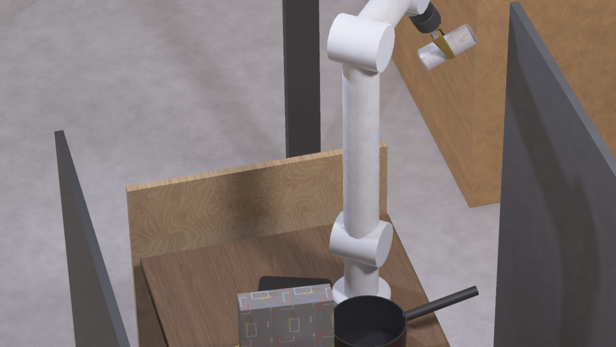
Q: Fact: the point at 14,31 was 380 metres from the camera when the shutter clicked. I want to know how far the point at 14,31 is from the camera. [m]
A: I think there's been a mix-up: it looks like 7.6 metres, not 380 metres.
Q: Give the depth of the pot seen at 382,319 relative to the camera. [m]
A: About 5.1 metres.
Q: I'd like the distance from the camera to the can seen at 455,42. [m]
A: About 5.3 metres.
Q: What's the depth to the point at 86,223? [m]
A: About 4.8 metres.
